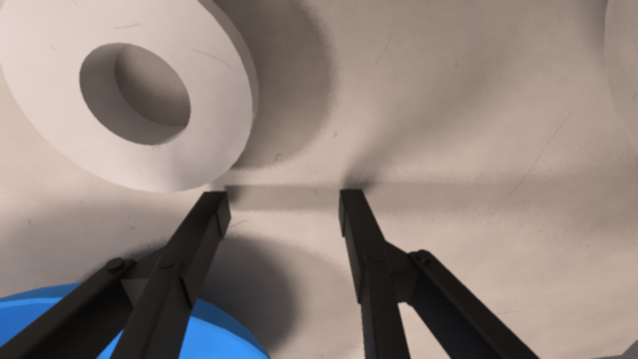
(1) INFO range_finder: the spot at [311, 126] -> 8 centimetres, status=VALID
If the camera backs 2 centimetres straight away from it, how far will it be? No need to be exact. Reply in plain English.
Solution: Going by the figure you gave, it's 10 centimetres.
